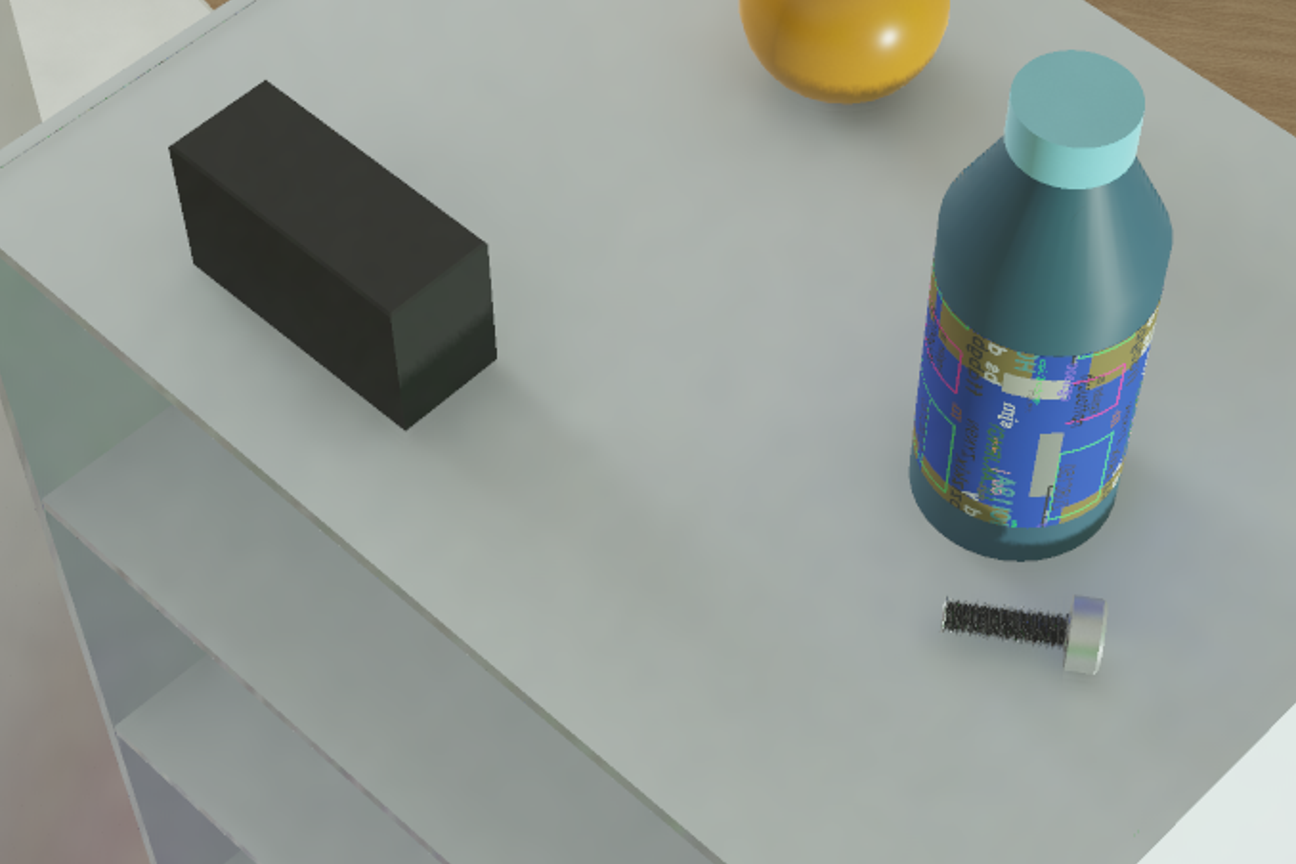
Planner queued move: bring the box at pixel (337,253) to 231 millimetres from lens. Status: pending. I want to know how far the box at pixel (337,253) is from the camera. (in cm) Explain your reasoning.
True span ≈ 9.8 cm
Opposite edges: (187, 133), (484, 368)
Apparent span = sqrt((484 - 187)^2 + (368 - 133)^2) = 379 px
Focal length ≈ 2760 px
Depth = focal length * true span / apparent span = 2760 * 9.8 / 379 = 71.4 cm
